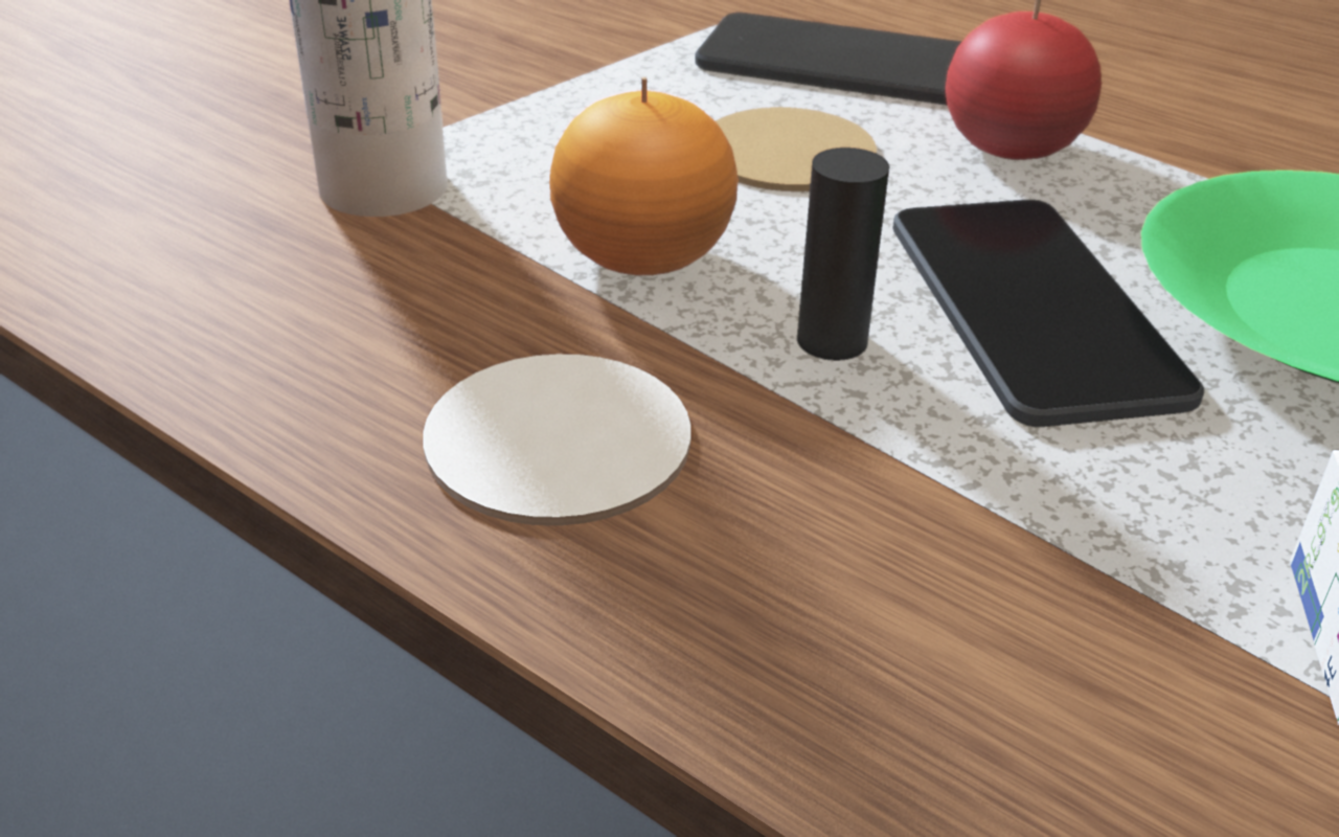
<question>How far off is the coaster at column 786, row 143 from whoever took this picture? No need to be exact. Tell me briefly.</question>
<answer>The coaster at column 786, row 143 sits 0.68 metres from the camera.</answer>
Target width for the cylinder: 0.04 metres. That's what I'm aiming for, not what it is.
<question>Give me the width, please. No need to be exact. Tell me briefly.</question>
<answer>The true width of the cylinder is 0.03 metres.</answer>
